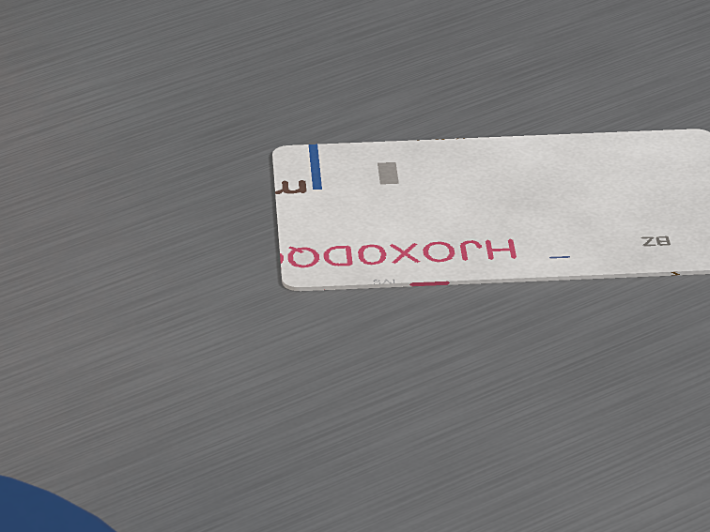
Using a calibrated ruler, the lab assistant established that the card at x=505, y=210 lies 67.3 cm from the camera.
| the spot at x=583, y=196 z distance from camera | 67.8 cm |
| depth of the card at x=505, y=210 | 67.3 cm |
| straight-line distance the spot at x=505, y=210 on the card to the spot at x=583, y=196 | 1.8 cm |
